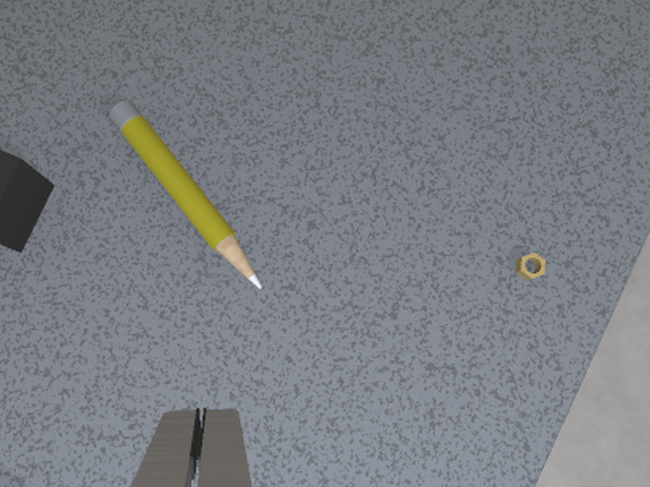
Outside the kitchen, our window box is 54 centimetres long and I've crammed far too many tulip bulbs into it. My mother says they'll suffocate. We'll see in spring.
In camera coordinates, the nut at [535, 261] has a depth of 32 centimetres.
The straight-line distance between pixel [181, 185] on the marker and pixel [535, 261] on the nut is 20 centimetres.
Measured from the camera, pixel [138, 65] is 32 centimetres away.
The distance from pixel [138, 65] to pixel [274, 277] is 15 centimetres.
